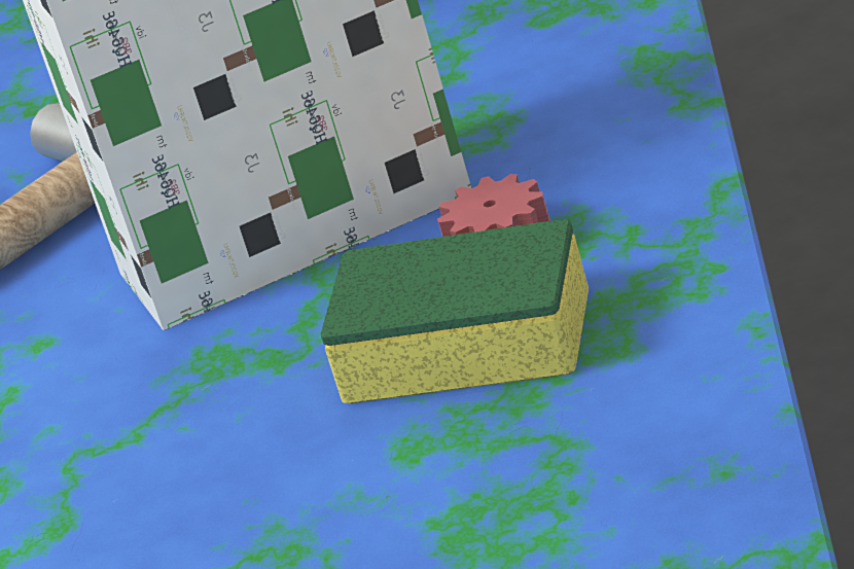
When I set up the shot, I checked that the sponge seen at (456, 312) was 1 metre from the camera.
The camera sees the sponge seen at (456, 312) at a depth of 1 metre.
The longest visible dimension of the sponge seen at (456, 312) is 0.08 metres.
